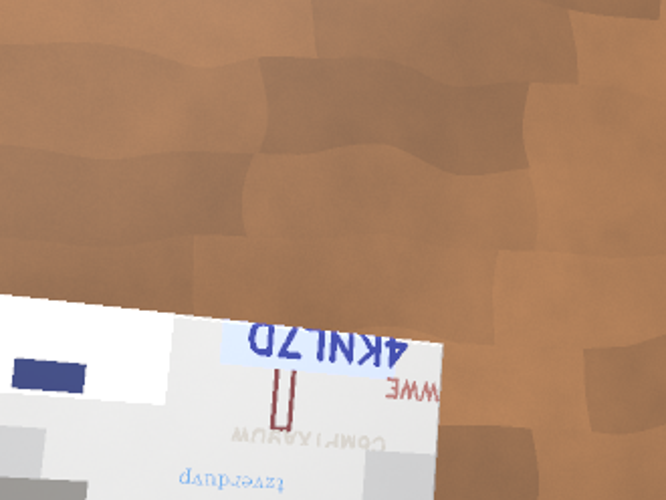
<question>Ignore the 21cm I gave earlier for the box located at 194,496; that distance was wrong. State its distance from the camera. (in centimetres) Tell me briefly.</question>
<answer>Its depth is about 16.2cm.</answer>
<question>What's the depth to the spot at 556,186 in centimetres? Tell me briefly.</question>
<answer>Depth: 26.8cm.</answer>
